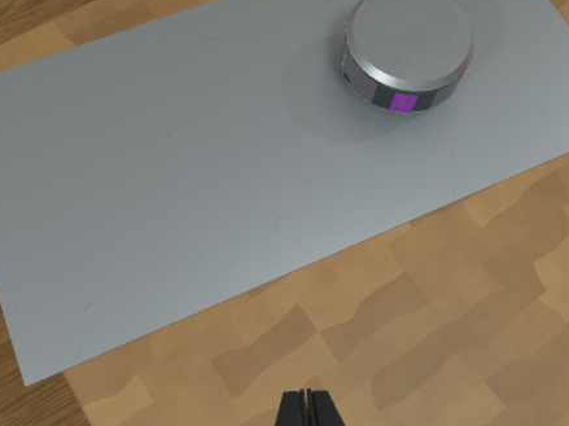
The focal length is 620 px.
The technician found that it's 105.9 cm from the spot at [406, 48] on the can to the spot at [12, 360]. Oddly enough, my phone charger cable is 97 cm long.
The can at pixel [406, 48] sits 38.8 cm from the camera.
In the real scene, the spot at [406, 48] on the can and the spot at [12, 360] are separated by 105.9 cm, point to point.
